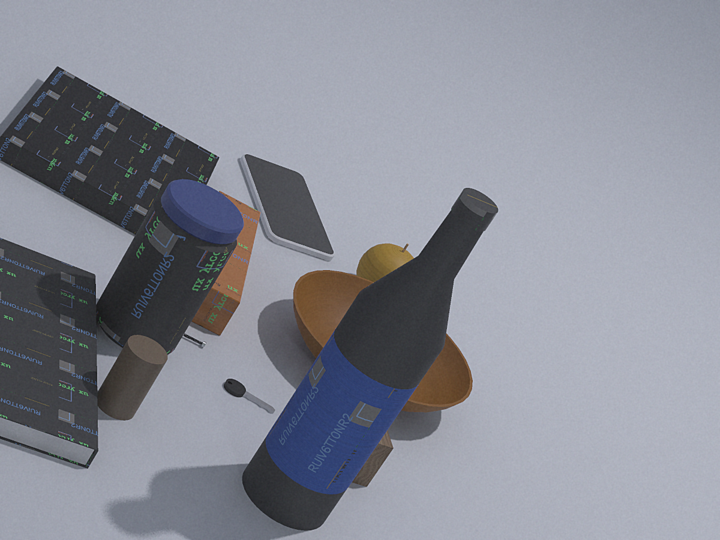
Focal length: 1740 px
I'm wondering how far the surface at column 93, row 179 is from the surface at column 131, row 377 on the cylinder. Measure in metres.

roughly 0.32 m

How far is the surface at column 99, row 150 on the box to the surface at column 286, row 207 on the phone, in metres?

Straight line: 0.23 m.

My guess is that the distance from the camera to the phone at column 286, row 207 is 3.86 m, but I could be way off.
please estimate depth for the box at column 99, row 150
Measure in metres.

1.66 m or so.

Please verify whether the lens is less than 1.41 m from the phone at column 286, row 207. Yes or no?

no

